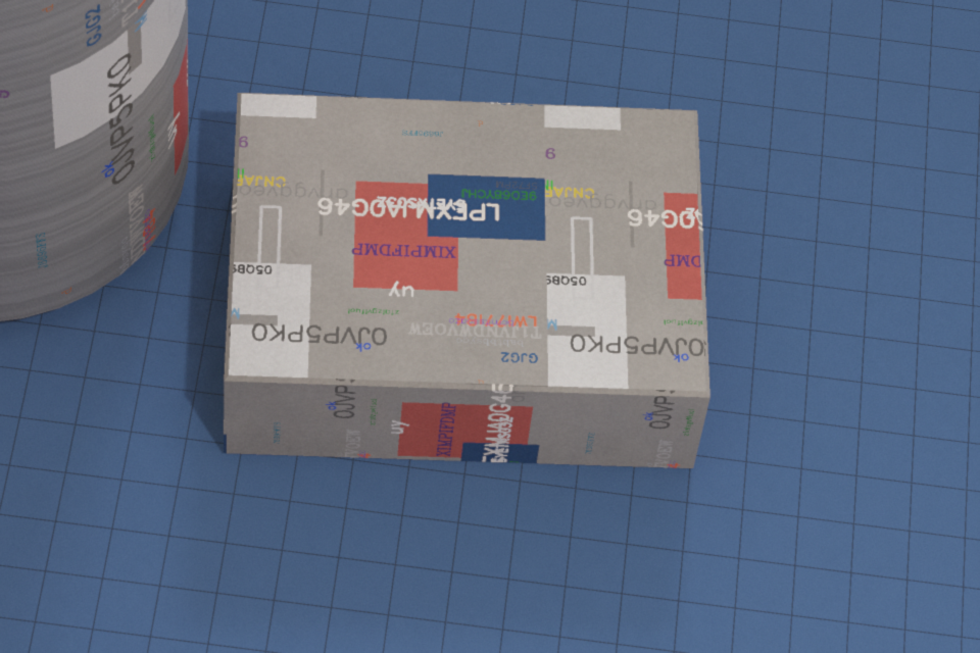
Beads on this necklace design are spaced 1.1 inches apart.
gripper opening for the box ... 3.4 inches
